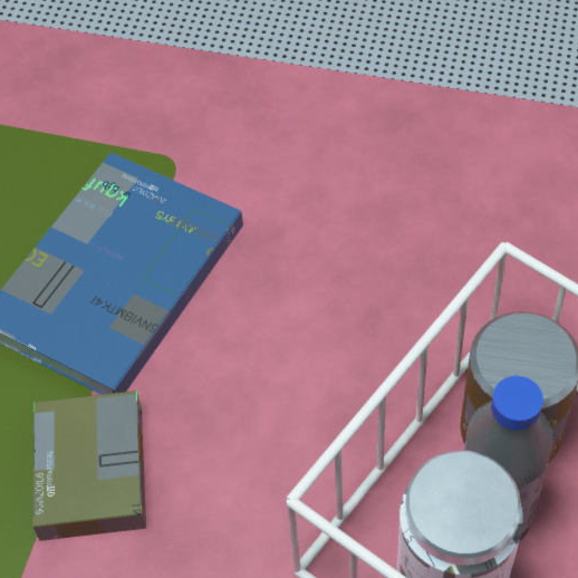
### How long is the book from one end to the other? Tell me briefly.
Along its longest axis, the book measures 180 millimetres.

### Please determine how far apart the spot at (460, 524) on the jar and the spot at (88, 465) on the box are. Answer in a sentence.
The vector from the spot at (460, 524) on the jar to the spot at (88, 465) on the box has a length of 291 millimetres.

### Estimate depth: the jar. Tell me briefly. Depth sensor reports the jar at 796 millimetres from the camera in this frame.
The jar sits 796 millimetres from the camera.

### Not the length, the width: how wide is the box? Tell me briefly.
The box has a width of 75 millimetres.

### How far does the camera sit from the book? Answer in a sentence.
In camera coordinates, the book has a depth of 1046 millimetres.

